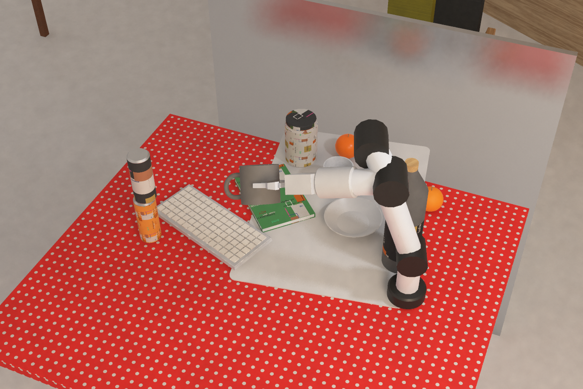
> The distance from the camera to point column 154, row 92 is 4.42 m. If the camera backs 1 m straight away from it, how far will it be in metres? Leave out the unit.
5.42
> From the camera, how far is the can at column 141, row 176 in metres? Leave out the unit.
2.02
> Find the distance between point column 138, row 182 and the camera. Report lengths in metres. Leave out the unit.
2.03
